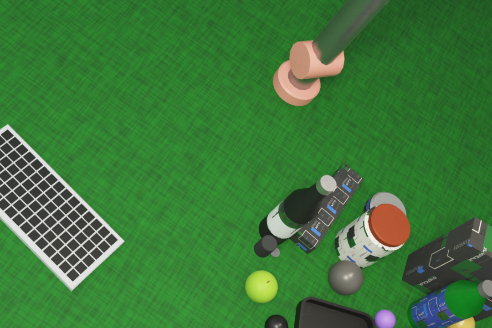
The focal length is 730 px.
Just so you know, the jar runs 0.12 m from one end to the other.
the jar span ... 0.12 m
